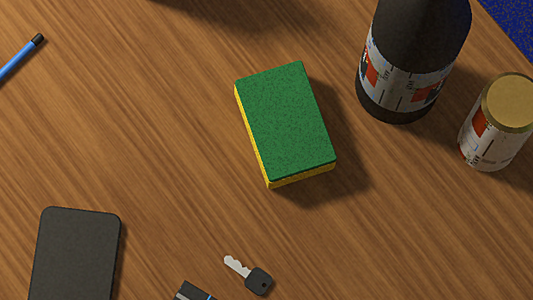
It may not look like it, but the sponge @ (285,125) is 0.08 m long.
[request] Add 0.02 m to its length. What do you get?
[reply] 0.1 m
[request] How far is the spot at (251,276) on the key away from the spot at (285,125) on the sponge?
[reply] approx. 0.11 m
